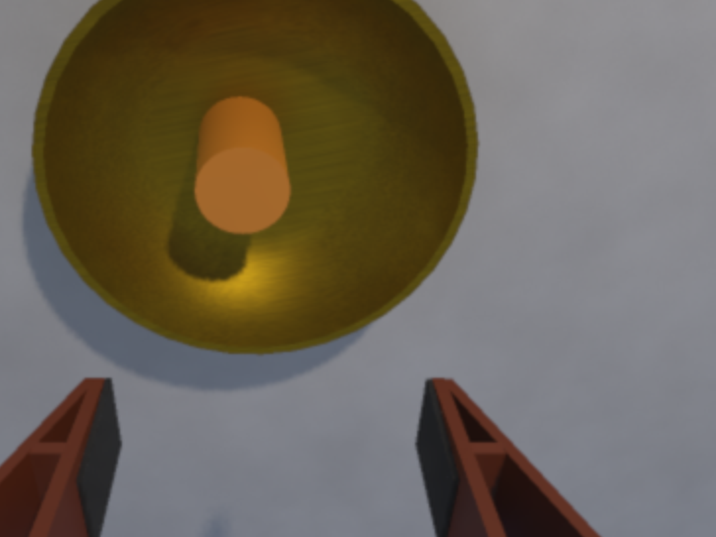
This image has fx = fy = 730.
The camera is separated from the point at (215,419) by 0.29 m.
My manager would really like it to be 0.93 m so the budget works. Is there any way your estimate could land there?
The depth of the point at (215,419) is 0.29 m.
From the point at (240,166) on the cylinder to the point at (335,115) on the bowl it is 0.05 m.
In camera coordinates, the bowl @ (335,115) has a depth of 0.23 m.
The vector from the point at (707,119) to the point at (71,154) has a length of 0.2 m.
